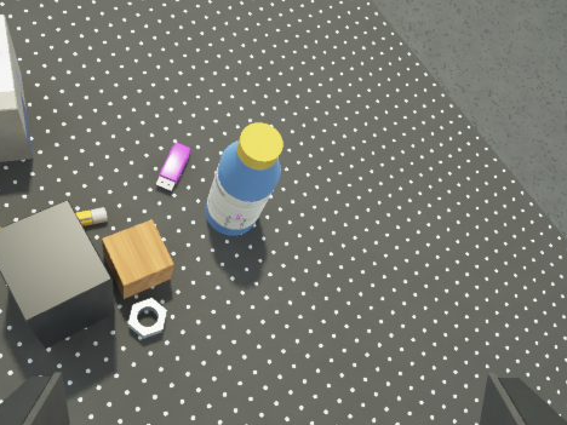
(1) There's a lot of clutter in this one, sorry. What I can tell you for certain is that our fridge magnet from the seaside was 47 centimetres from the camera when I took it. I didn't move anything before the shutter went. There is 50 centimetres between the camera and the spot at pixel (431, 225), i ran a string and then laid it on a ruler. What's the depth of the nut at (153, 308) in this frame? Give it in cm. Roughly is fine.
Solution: That's 40 centimetres.
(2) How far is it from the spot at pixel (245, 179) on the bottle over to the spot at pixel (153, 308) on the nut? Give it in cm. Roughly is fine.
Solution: I get 12 centimetres.
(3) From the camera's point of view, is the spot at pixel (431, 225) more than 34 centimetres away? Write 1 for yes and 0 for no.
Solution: 1
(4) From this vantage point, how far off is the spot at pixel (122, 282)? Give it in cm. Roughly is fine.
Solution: That's 38 centimetres.
